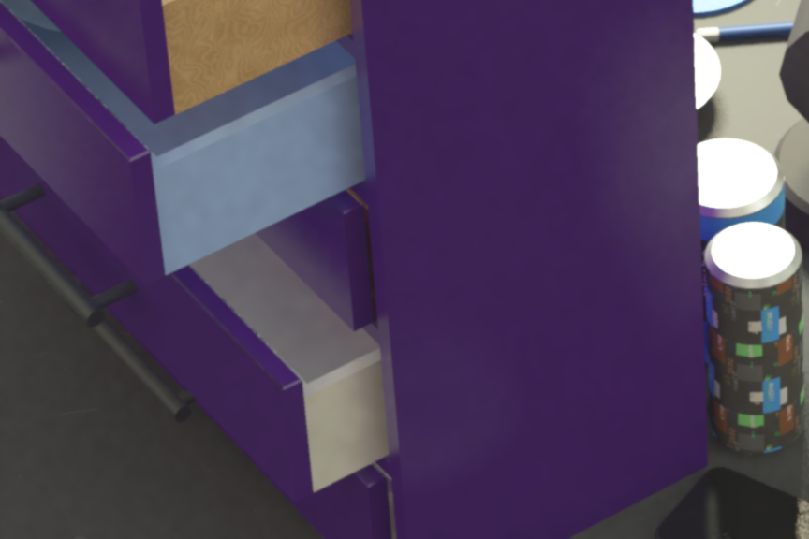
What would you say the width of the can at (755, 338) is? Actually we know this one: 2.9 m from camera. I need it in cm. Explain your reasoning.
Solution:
Distance from the camera ≈ 290.0 cm (from the question)
Edges: (707, 339), (802, 338)
Span in pixels = √((802 - 707)² + (339 - 338)²) = 95 px
Focal length ≈ 5350 px
Real span = distance from the camera · span in pixels / focal length = 290.0 · 95 / 5350 = 5.1 cm
